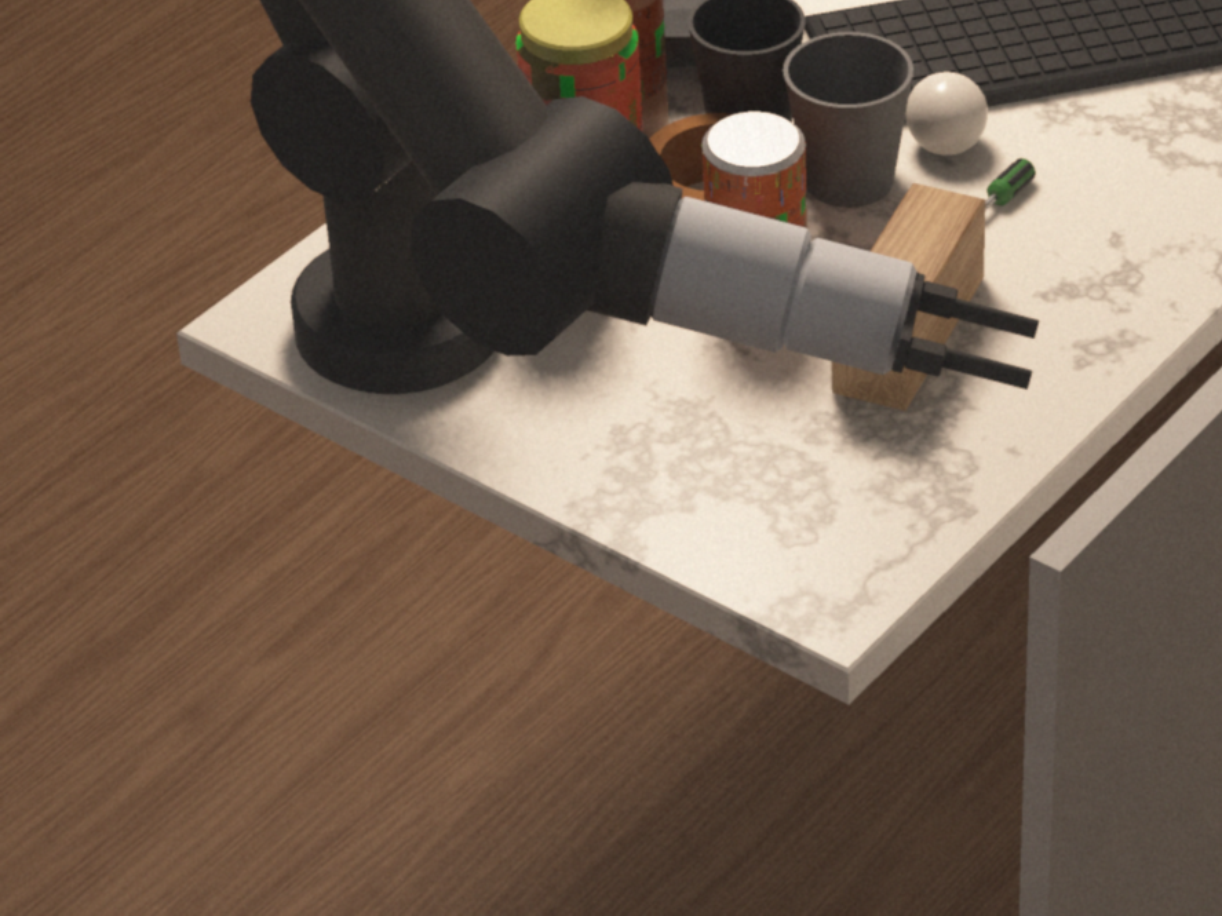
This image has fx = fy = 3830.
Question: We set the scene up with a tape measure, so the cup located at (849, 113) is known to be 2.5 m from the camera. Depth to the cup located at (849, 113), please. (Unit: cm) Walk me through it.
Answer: Depth ≈ 250.0 cm, as given
Answer: 250.0 cm
